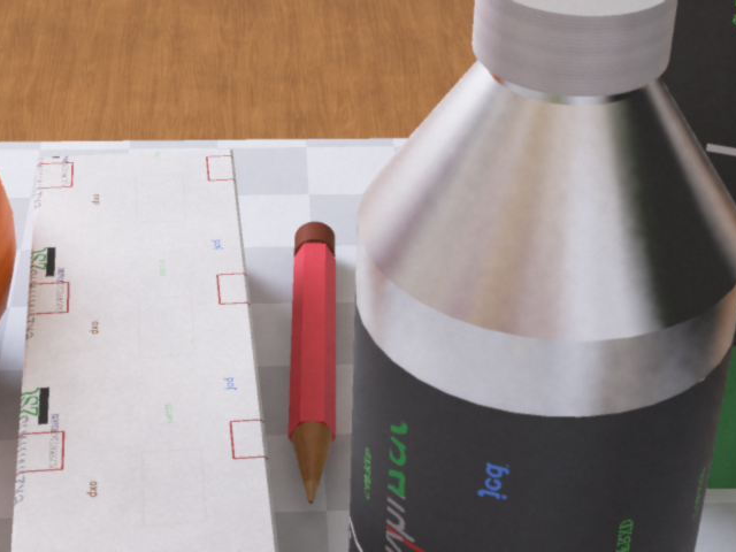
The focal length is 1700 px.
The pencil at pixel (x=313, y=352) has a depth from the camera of 39.9 centimeters.
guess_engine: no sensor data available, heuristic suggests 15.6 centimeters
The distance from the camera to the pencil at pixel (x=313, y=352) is 39.9 centimeters.
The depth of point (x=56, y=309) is 36.8 centimeters.
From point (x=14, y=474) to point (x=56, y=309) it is 3.9 centimeters.
